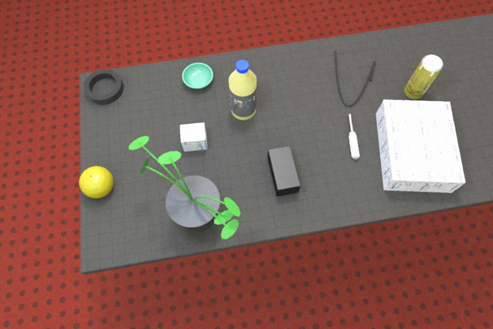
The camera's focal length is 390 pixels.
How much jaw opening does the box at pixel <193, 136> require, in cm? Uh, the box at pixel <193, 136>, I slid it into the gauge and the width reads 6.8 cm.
6.8 cm
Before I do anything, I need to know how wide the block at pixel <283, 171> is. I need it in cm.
About 6.7 cm
